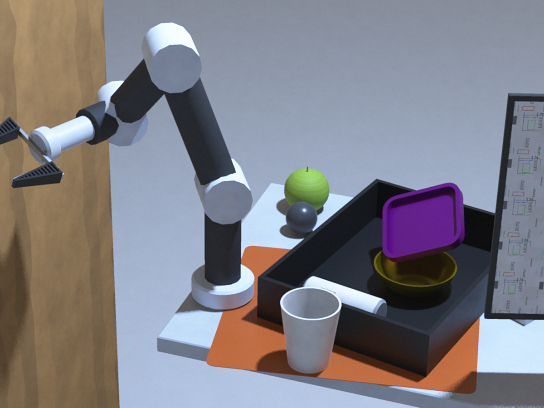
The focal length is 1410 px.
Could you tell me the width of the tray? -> around 14 centimetres
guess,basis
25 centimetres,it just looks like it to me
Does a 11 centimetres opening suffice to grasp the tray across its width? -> no
